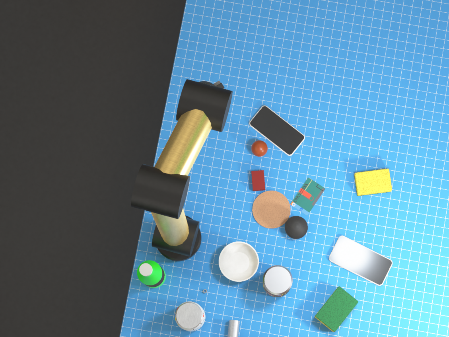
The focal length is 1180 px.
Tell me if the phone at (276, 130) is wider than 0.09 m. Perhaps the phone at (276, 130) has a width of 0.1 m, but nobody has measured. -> No.
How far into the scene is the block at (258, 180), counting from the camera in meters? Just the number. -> 3.04
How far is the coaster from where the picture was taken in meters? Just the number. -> 3.04
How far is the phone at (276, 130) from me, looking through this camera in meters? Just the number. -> 3.07
